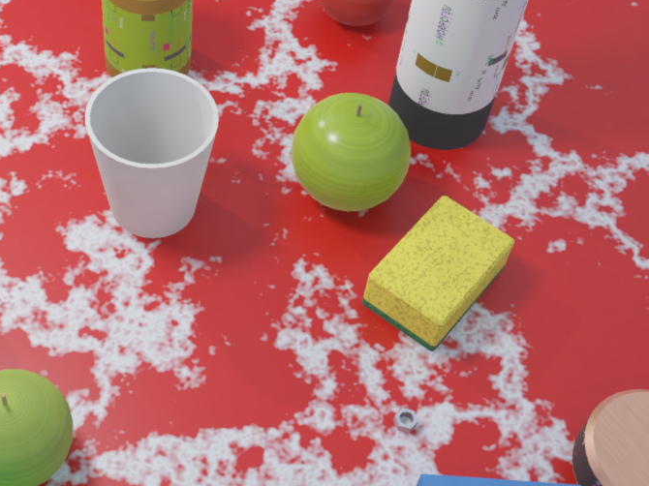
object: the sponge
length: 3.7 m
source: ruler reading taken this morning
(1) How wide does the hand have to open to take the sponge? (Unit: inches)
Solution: approx. 2.5 inches
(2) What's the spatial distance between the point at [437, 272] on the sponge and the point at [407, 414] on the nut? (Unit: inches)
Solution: approx. 3.8 inches
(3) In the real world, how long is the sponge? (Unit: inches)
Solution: 3.7 m can't be right. It looks like about 3.7 inches.
